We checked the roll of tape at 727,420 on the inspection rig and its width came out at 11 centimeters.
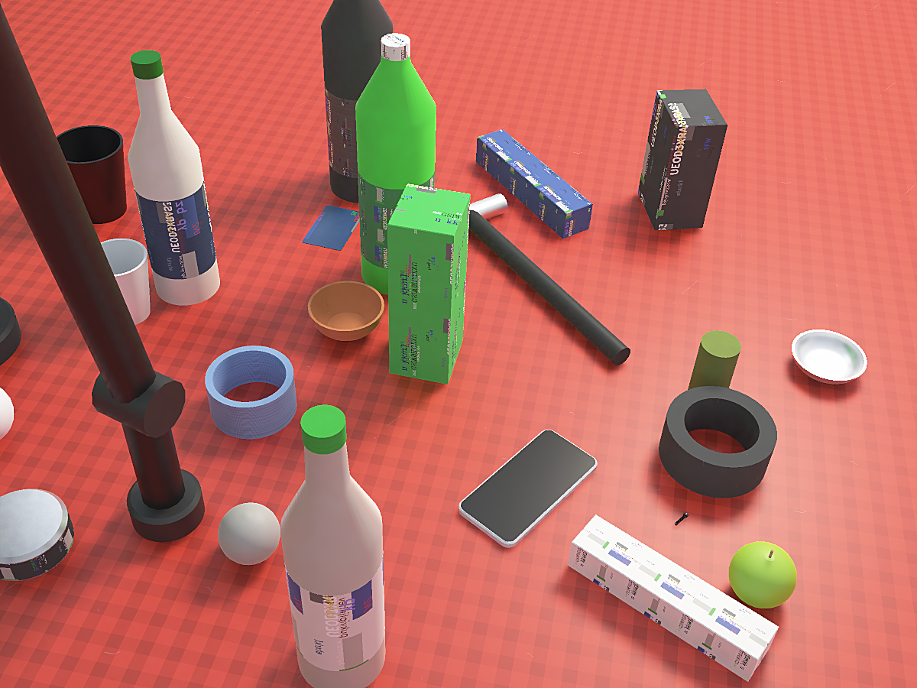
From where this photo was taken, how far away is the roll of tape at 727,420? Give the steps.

Actual span: about 11.0 cm (your figure)
Endpoints: (664, 424), (769, 459)
Span in the image = sqrt((769 - 664)^2 + (459 - 424)^2) = 111 px
Focal length: about 1030 px
Distance from the camera = focal length * actual span / span in the image = 1030 * 11.0 / 111 = 102.1 cm
